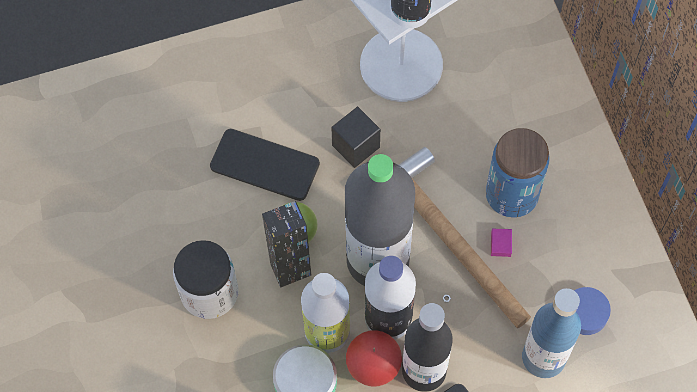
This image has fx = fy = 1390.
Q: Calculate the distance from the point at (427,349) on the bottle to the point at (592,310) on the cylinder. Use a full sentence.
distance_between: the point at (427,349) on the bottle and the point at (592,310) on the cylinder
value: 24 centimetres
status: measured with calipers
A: The straight-line distance between the point at (427,349) on the bottle and the point at (592,310) on the cylinder is 24 centimetres.
